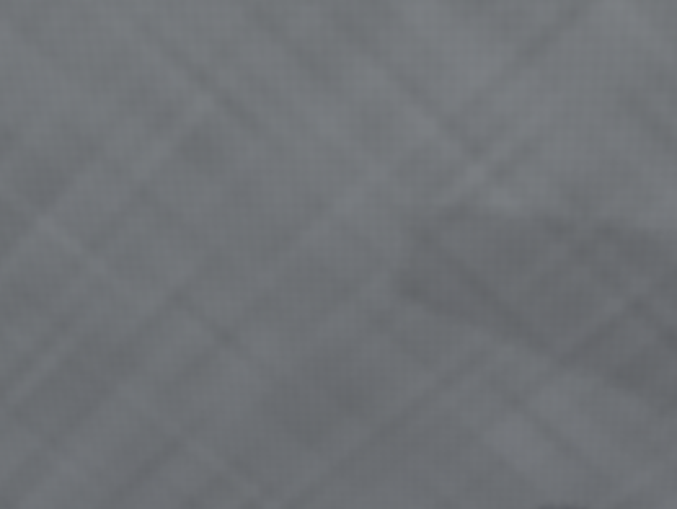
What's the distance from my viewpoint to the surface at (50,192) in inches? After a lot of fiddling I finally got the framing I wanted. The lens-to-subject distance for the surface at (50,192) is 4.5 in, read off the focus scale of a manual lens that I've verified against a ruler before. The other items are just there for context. 4.5 in
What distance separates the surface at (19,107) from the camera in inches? approx. 4.4 in
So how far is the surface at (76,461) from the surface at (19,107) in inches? approx. 1.7 in
